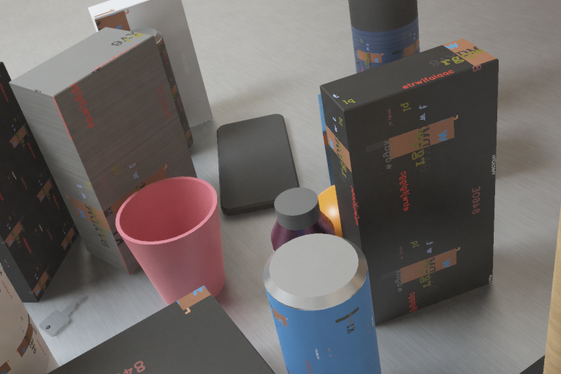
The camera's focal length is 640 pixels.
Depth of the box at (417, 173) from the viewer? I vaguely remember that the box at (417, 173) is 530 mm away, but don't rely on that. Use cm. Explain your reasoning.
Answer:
True size ≈ 10.0 cm
Edges: (336, 194), (495, 170)
Size in pixels = sqrt((495 - 336)^2 + (194 - 170)^2) = 161 px
Depth = focal length * true size / size in pixels = 640 * 10.0 / 161 = 39.8 cm
